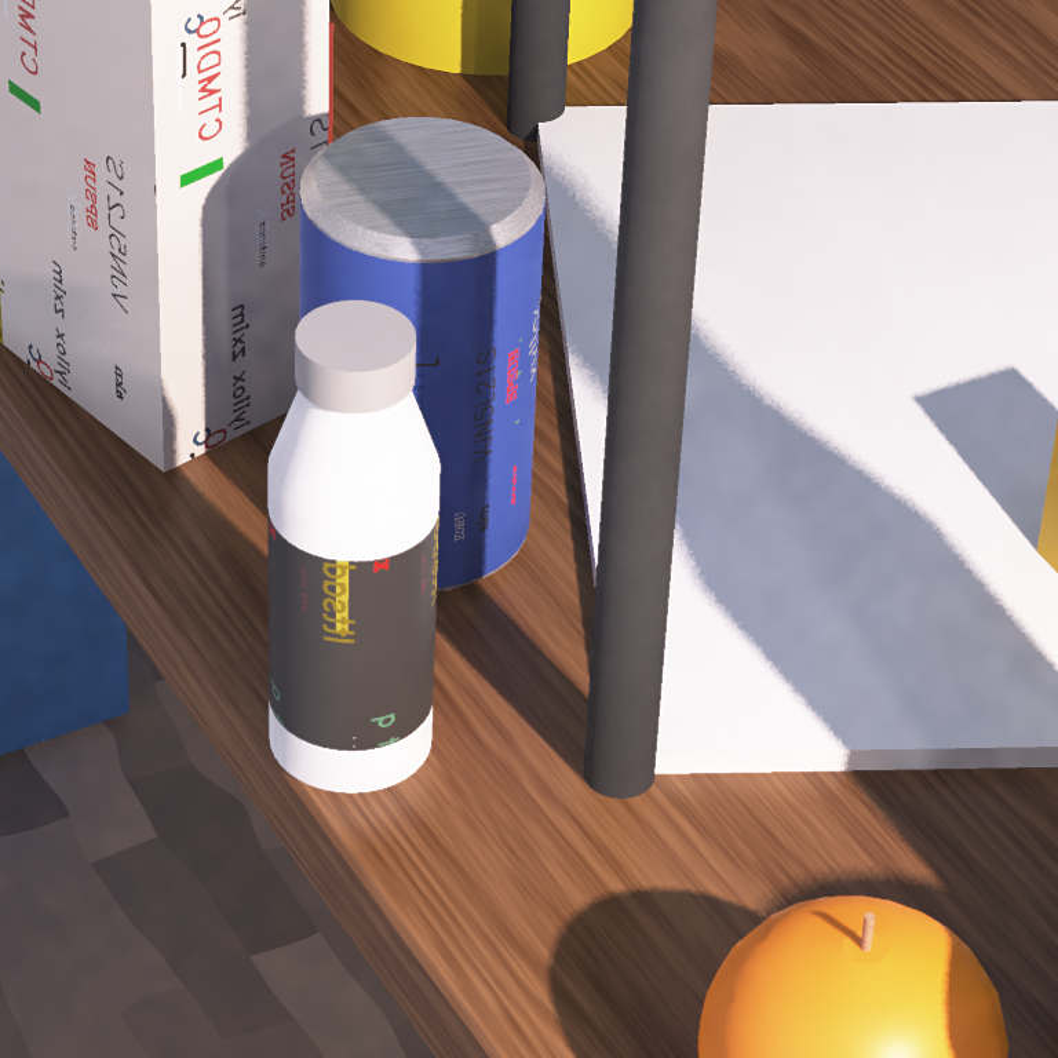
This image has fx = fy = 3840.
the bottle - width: 4.3 centimetres
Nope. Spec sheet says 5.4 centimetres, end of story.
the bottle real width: 5.4 centimetres
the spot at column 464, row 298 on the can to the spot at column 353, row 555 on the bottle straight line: 11.1 centimetres
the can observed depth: 127.7 centimetres
